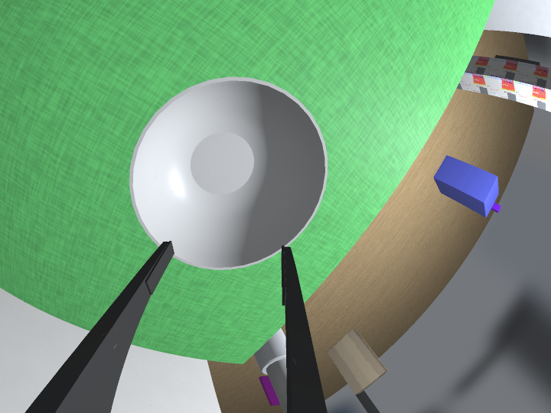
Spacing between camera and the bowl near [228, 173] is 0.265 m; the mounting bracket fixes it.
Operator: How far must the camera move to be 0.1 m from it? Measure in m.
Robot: 0.165
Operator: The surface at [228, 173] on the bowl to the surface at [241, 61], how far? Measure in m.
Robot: 0.124
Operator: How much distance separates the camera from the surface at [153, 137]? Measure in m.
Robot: 0.182
